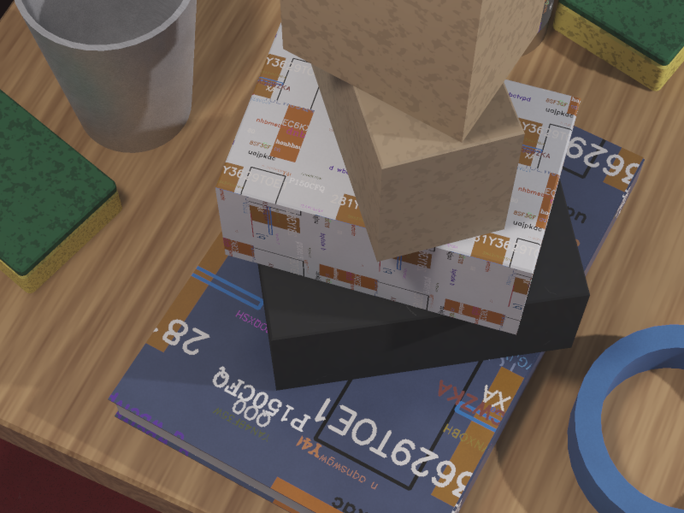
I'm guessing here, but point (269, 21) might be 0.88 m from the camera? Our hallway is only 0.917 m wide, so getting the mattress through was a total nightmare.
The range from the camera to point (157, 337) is 0.66 m.
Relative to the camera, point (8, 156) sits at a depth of 0.699 m.
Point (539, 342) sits 0.645 m from the camera.
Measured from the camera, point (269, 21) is 0.767 m away.
